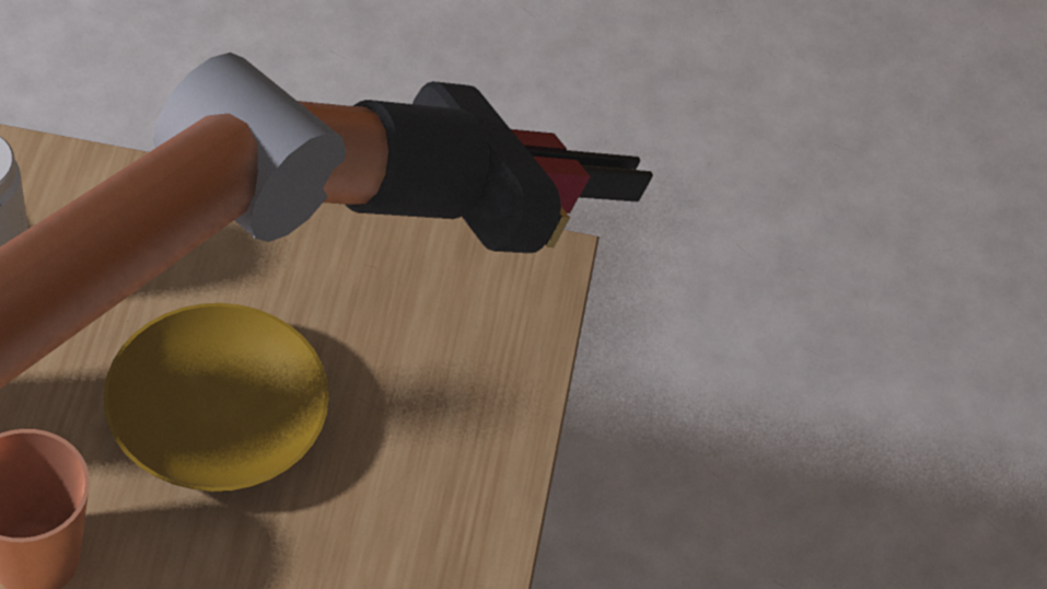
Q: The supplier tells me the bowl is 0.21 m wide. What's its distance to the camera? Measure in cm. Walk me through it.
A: Actual size ≈ 21.0 cm (given)
Opposite edges: (104, 397), (328, 397)
Apparent size = 328 - 104 = 224 px
Focal length ≈ 2330 px
Depth = focal length * actual size / apparent size = 2330 * 21.0 / 224 = 218.4 cm
